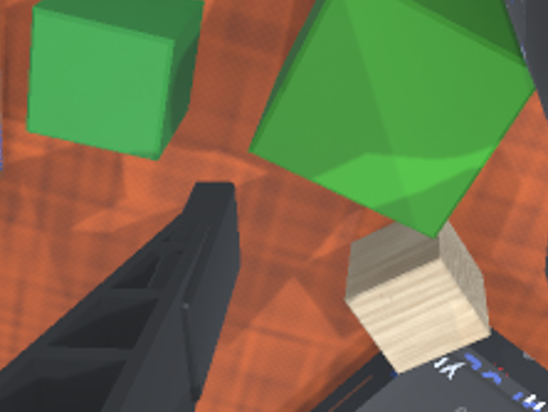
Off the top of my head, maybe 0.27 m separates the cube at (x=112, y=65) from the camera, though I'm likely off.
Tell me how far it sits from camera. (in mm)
Close to 196 millimetres.
